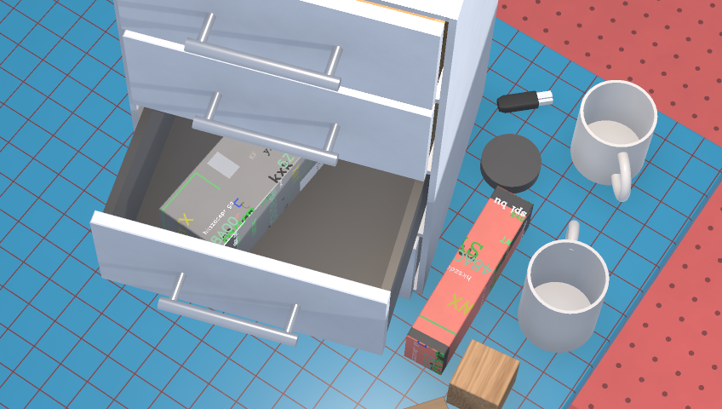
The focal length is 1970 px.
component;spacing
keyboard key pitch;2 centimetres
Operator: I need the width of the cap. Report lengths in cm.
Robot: 6
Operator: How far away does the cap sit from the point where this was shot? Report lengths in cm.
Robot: 192
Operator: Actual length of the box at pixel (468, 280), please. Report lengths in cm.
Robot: 19
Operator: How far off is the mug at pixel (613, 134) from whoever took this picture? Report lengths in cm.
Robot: 195
